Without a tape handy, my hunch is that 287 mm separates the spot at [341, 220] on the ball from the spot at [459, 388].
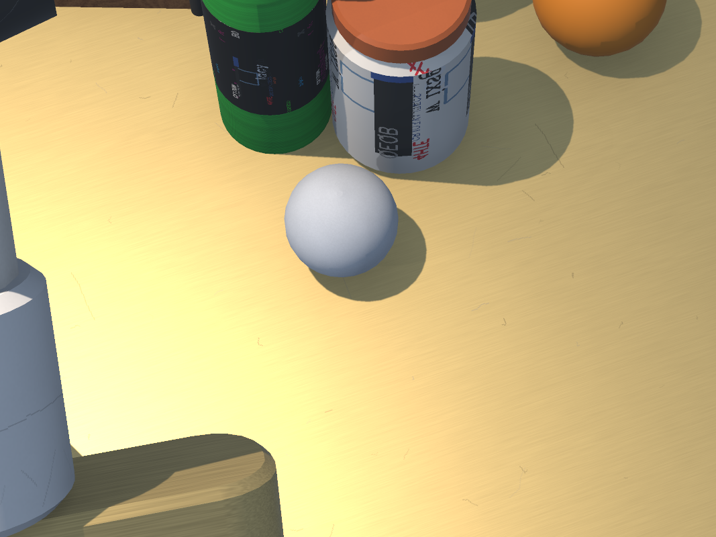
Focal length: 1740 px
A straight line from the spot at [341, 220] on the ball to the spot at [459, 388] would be 102 mm long.
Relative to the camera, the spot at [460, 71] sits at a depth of 839 mm.
